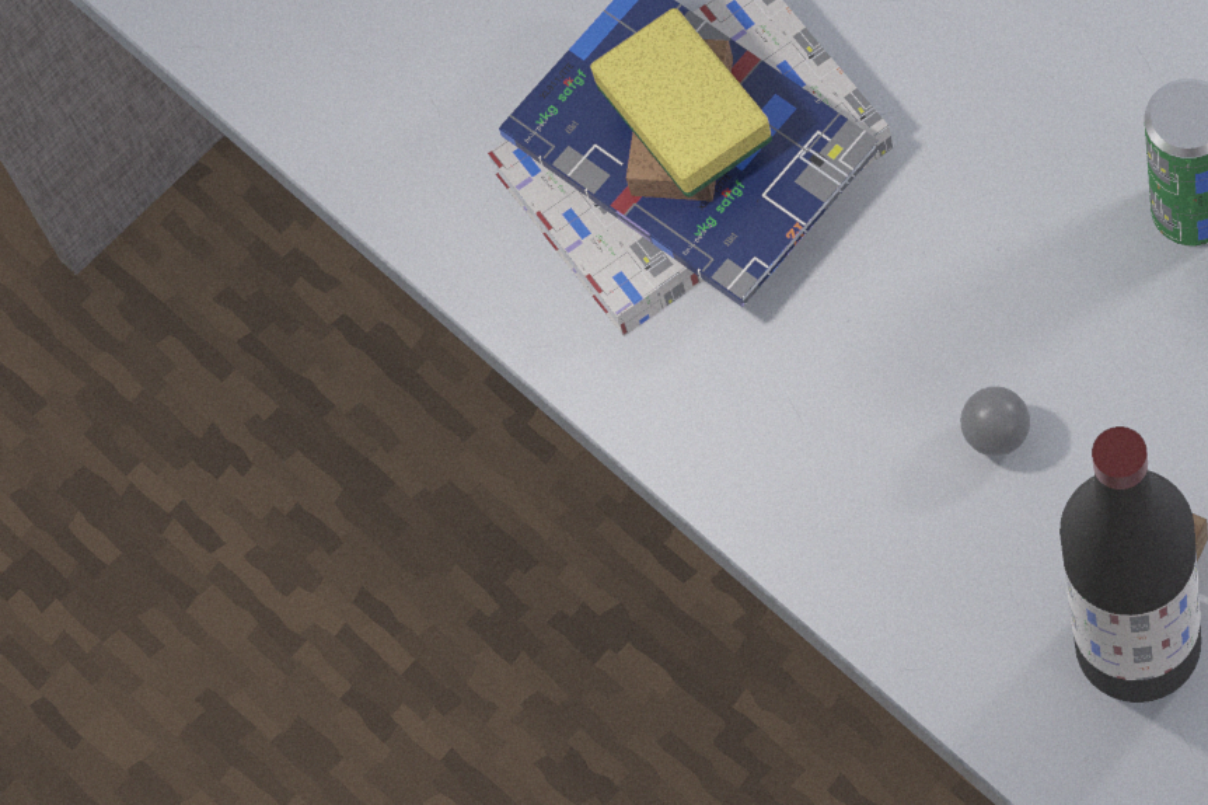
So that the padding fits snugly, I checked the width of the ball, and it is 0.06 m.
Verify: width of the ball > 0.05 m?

Yep.

